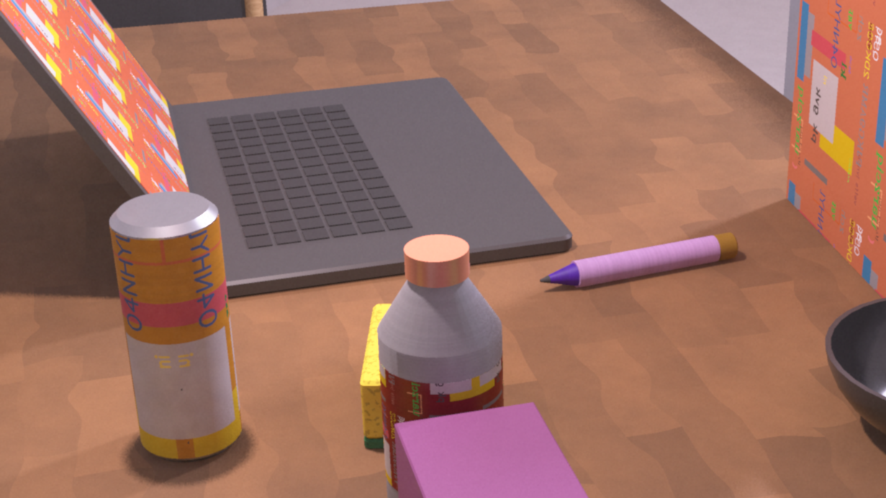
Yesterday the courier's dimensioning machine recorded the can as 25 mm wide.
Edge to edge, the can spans 25 mm.
